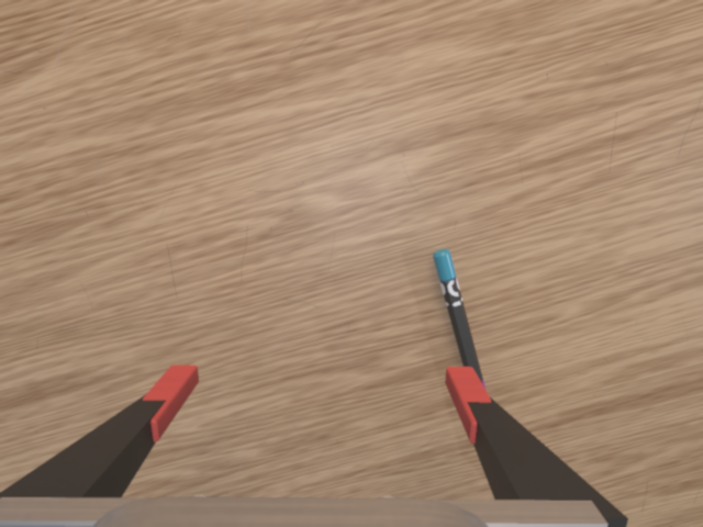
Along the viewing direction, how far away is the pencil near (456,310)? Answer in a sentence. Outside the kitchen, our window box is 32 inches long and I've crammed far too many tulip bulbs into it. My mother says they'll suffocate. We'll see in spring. The range from the camera to the pencil near (456,310) is 6.6 inches.
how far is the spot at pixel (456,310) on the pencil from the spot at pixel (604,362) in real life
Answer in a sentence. The straight-line distance between the spot at pixel (456,310) on the pencil and the spot at pixel (604,362) is 3.3 inches.
